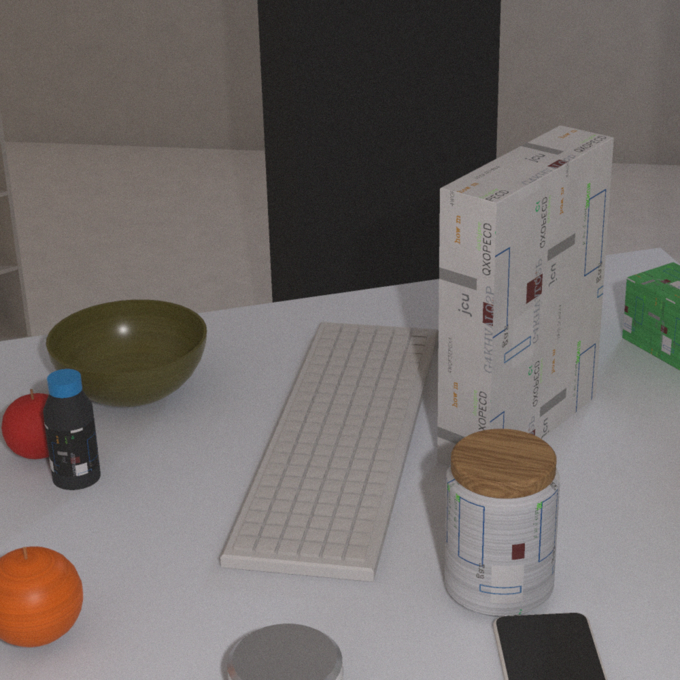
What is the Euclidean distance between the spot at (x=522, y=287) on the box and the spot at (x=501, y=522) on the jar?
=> 252 millimetres
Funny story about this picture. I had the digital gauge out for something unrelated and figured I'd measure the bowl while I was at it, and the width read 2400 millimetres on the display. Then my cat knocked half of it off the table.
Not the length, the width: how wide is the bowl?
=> 2400 millimetres can't be right. It looks like about 151 millimetres.
